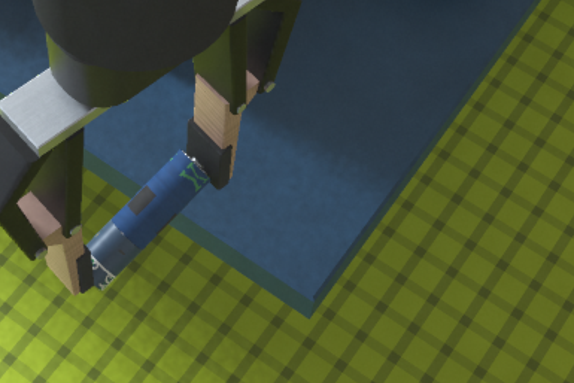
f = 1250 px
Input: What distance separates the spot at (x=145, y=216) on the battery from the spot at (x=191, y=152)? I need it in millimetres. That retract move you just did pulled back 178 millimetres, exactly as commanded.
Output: 36 millimetres
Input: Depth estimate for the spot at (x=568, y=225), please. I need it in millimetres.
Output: Close to 1414 millimetres.
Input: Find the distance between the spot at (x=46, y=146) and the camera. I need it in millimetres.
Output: Approximately 390 millimetres.
